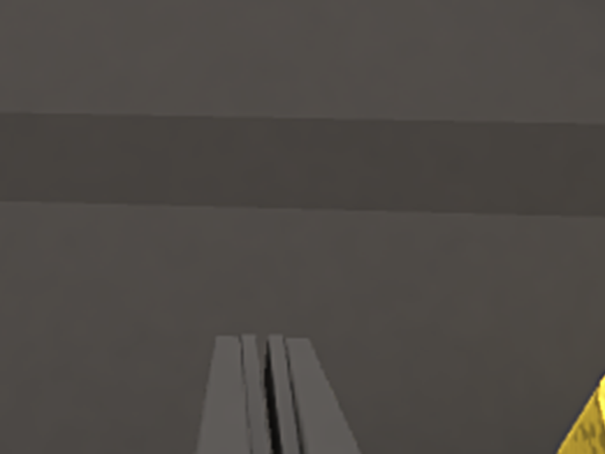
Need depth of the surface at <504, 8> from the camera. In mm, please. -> Roughly 165 mm
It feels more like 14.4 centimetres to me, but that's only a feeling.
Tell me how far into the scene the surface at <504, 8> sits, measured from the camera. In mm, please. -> Roughly 165 mm
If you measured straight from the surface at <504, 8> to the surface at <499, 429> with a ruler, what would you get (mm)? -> Roughly 61 mm
